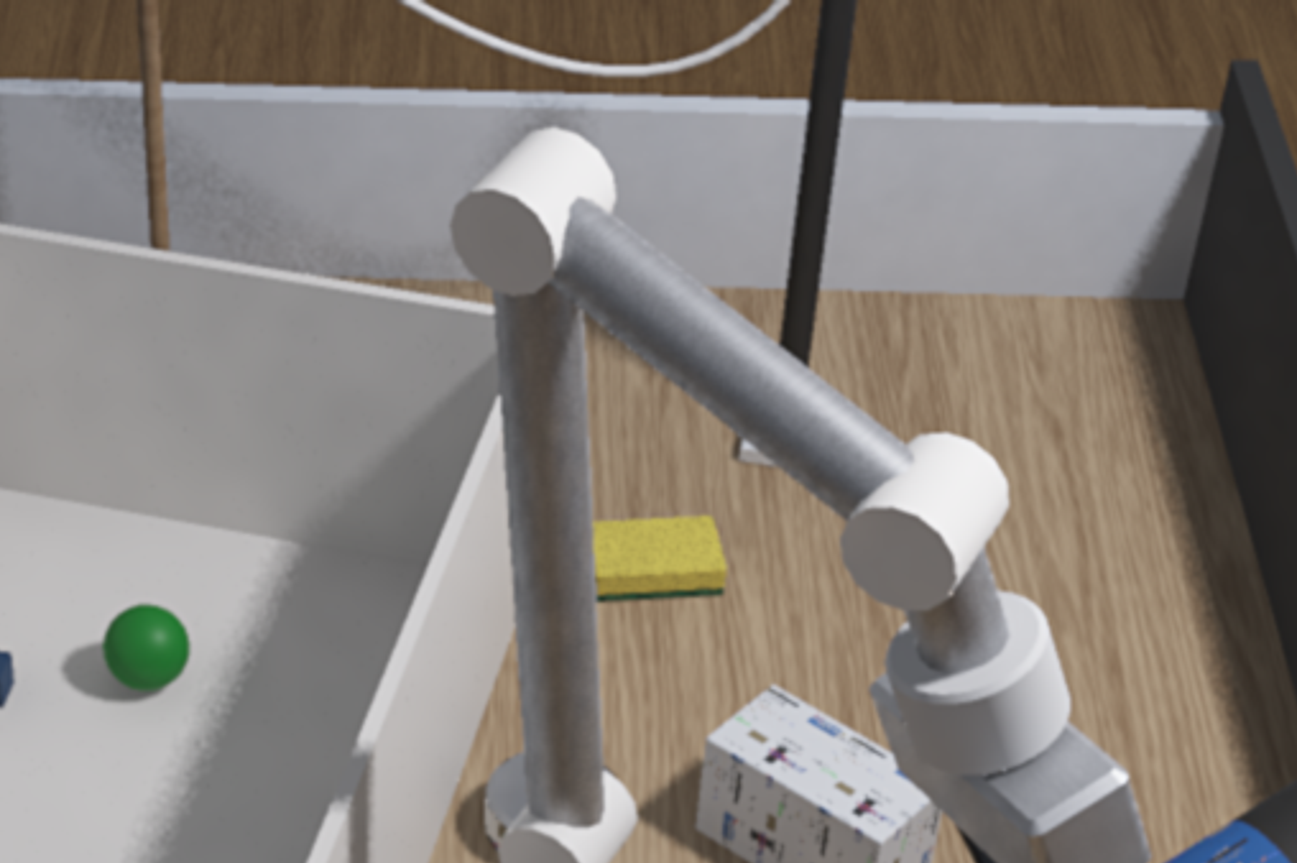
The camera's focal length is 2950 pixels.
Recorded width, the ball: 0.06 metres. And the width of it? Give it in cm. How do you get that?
Actual size = 6.0 cm, as given
Answer: 6.0 cm
